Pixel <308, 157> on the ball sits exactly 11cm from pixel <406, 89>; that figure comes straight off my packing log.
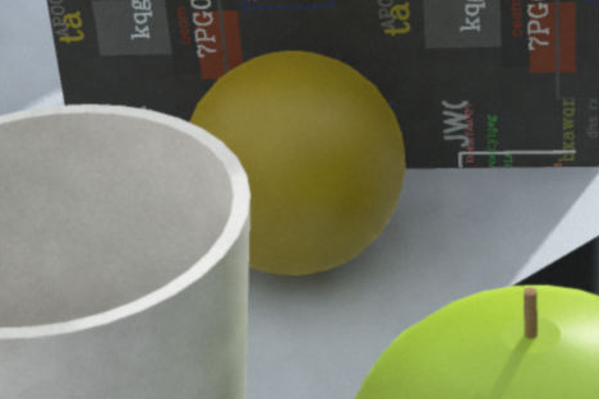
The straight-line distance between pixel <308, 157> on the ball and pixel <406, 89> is 11cm.
